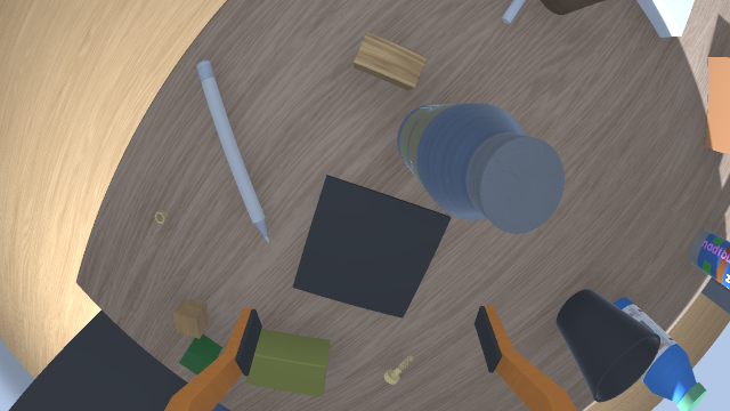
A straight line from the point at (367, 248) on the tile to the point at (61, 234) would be 2.009 m long.
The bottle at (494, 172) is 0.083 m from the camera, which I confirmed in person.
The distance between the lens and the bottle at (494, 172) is 0.083 m.
